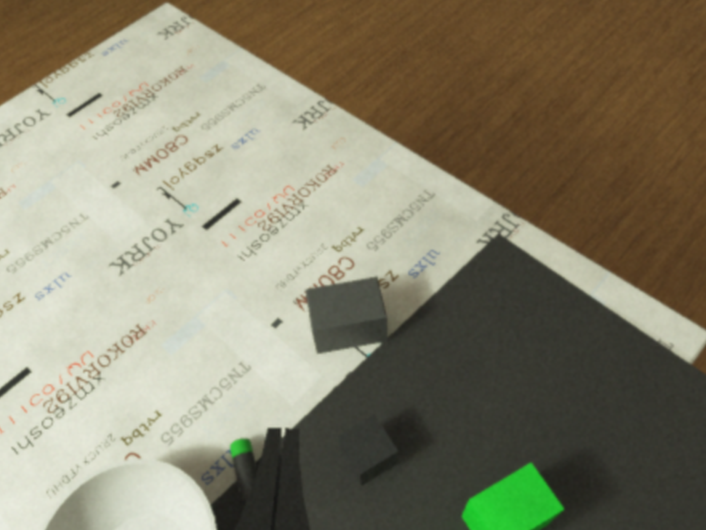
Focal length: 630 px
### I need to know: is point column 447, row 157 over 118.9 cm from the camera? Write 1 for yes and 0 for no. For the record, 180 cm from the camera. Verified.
1

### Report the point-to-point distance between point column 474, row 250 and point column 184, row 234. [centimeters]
30.9

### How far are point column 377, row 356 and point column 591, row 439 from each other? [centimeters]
19.6

